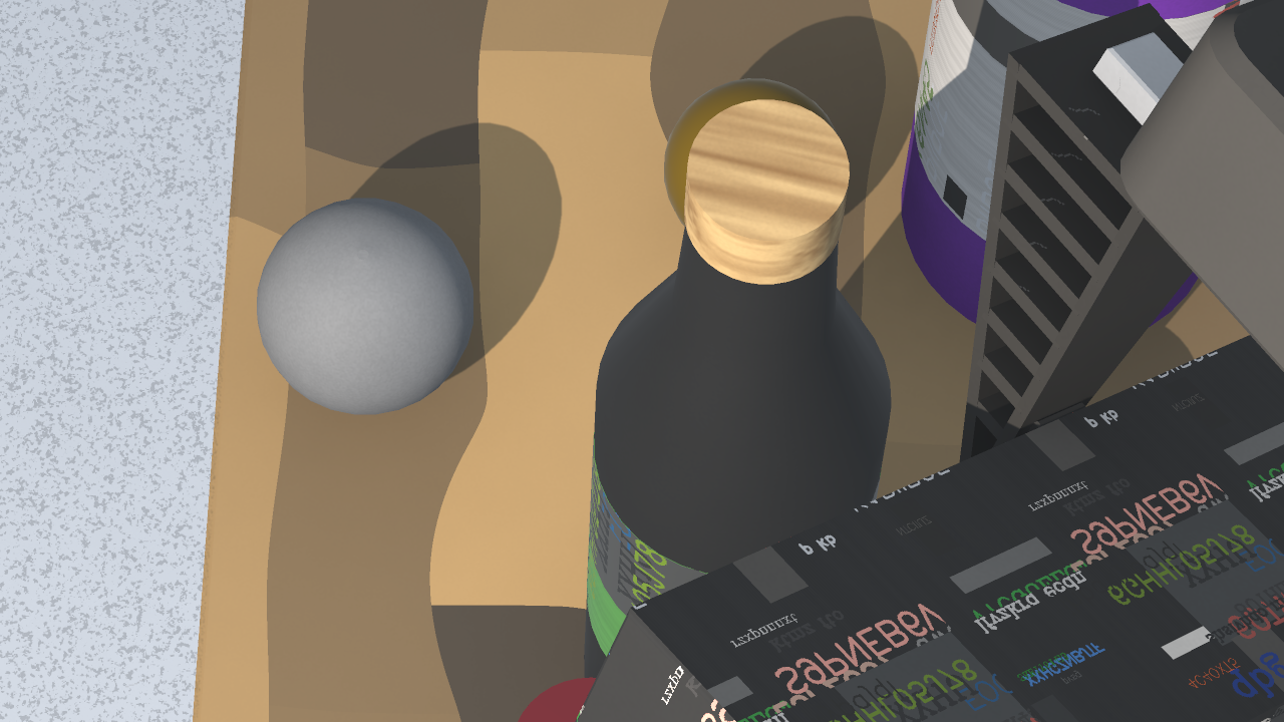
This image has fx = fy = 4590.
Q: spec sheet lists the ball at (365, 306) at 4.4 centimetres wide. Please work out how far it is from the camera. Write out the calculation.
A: Physical span ~ 4.4 cm, as given
Edge pixels: (257, 306), (472, 306)
Span in pixels = 472 - 257 = 215 px
Distance = focal length * physical span / span in pixels = 4590 * 4.4 / 215 = 93.9 cm
